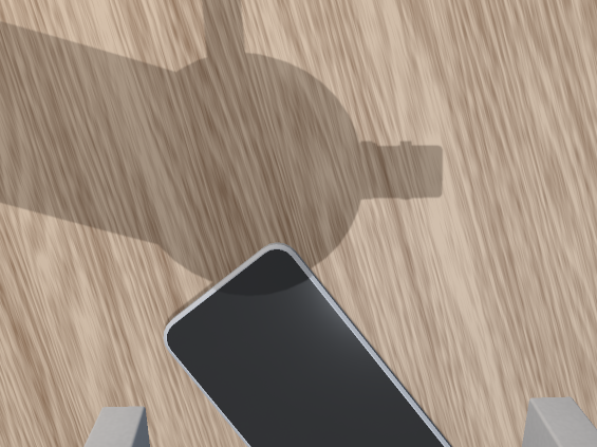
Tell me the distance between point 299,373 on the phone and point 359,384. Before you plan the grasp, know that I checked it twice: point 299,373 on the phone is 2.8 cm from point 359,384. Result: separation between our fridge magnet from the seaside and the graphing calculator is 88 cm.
2.8 cm
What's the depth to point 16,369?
about 29 cm
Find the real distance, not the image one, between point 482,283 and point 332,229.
about 7.3 cm
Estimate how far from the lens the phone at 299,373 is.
about 27.8 cm
